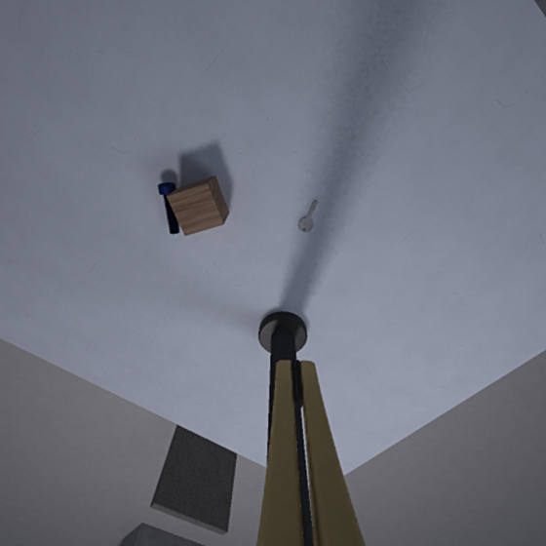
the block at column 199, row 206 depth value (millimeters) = 399
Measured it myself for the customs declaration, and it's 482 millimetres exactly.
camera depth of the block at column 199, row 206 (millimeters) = 482
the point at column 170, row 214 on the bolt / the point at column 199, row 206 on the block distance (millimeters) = 87
